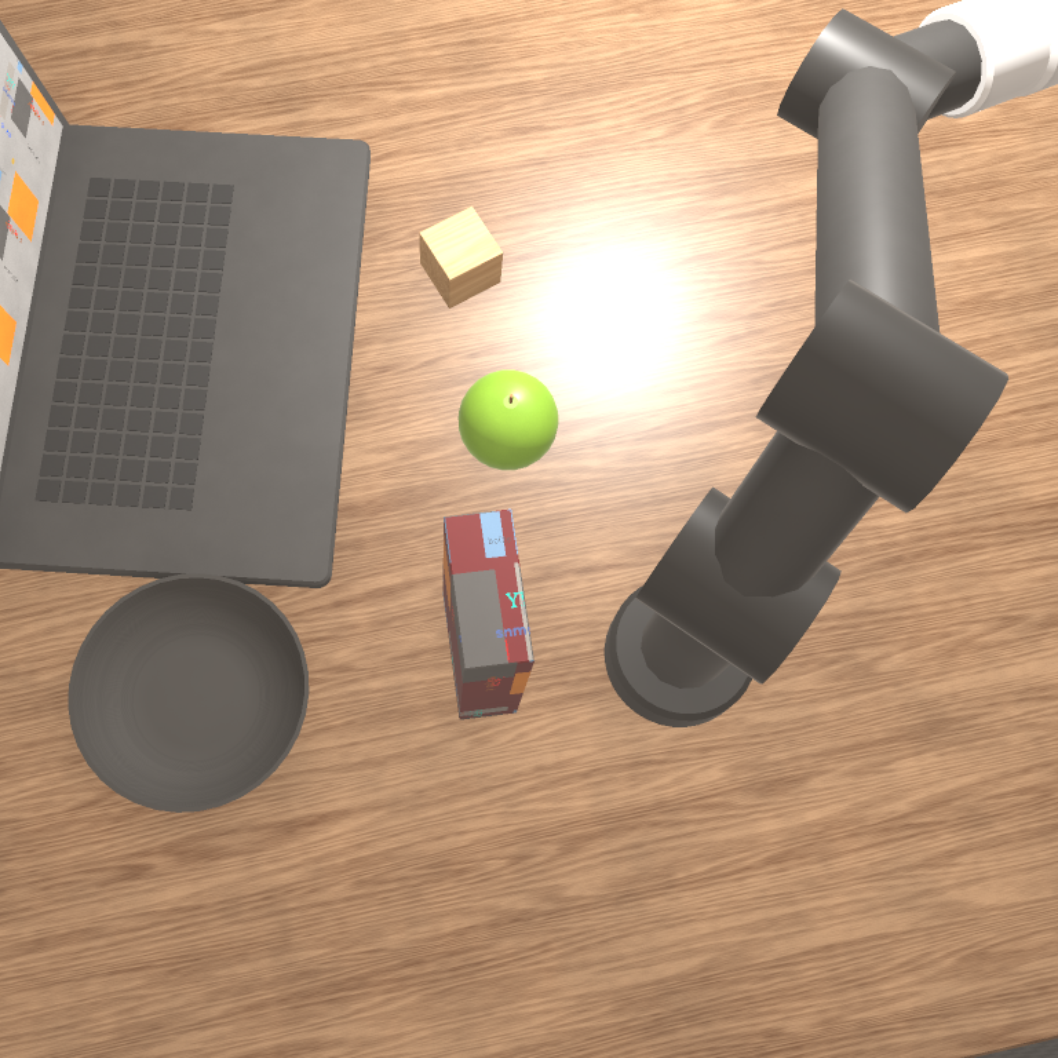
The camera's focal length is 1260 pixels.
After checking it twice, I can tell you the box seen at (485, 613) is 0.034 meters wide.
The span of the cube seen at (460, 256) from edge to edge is 0.042 meters.
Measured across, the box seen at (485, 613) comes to 0.034 meters.
